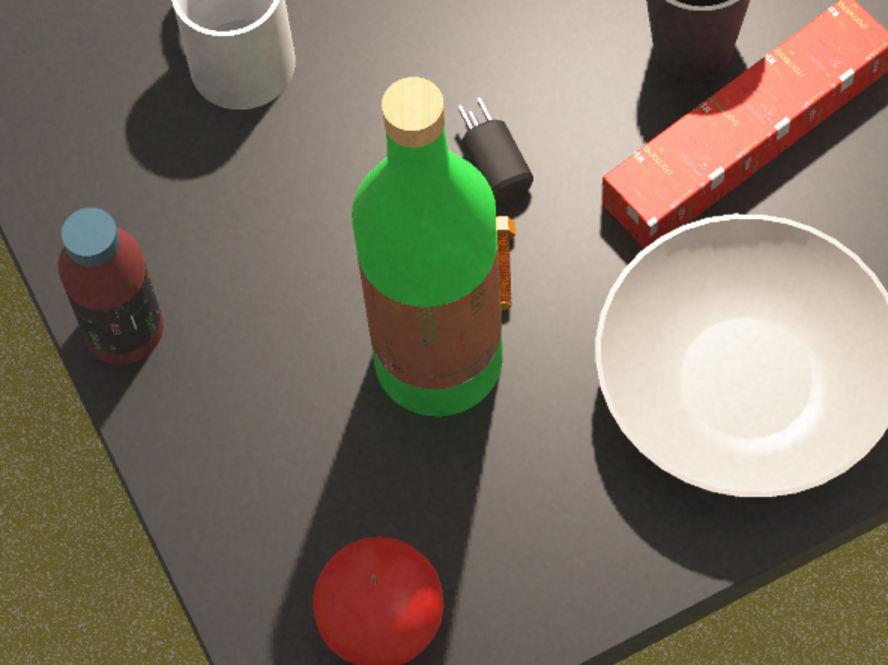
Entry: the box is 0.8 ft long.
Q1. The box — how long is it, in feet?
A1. 0.8

